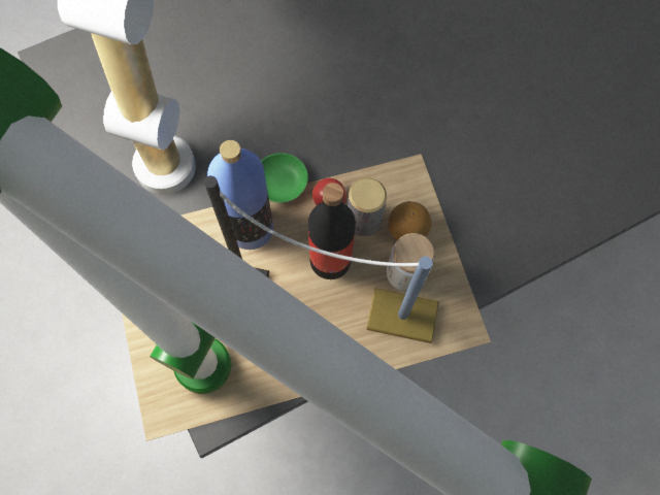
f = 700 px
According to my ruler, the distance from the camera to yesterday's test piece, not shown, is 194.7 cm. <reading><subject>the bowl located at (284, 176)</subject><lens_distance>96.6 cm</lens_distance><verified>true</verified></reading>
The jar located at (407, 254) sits 84.3 cm from the camera.
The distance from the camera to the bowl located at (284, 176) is 96.6 cm.
